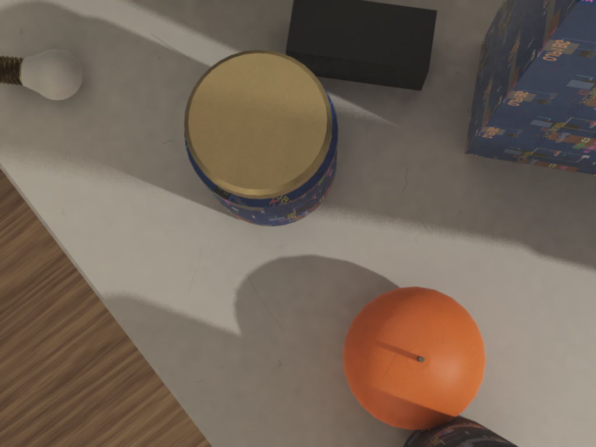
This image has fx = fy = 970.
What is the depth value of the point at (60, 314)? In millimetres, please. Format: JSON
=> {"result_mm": 1284}
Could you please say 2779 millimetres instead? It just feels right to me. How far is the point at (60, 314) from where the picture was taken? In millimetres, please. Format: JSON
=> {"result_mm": 1284}
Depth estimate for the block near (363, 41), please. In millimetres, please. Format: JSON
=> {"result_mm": 450}
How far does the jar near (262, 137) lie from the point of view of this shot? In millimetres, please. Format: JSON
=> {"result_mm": 386}
